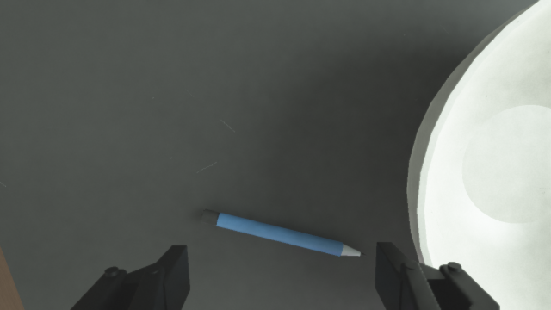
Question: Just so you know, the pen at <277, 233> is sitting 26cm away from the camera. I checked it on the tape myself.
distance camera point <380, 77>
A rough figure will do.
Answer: 25cm.

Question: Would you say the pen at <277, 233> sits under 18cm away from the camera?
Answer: No.

